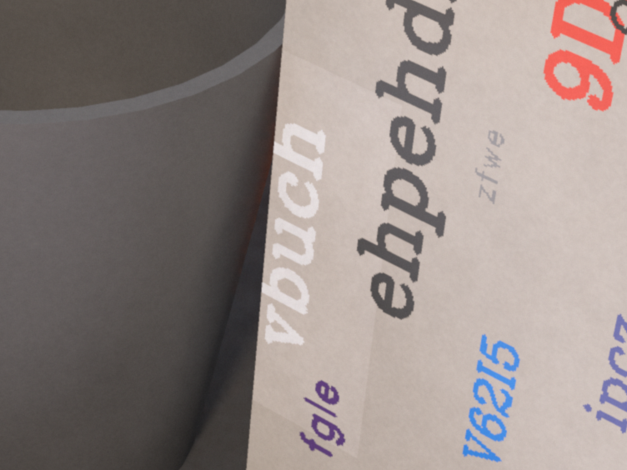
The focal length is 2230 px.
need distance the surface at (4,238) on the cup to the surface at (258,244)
12 cm.

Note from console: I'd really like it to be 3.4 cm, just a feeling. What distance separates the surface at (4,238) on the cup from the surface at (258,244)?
12 cm.

